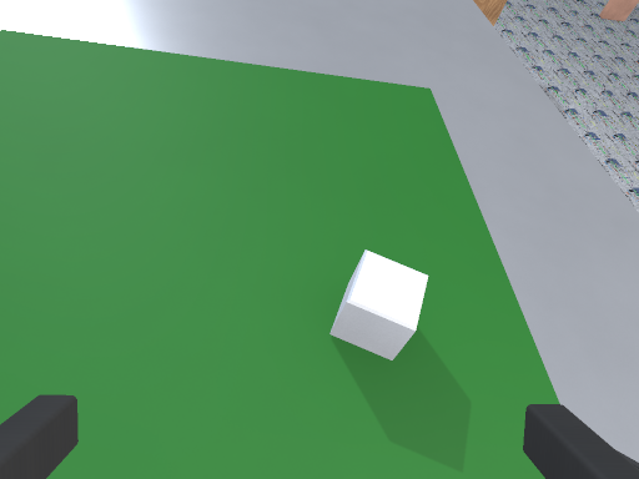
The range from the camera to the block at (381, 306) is 17.6 centimeters.
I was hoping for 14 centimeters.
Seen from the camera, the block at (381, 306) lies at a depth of 17.6 centimeters.
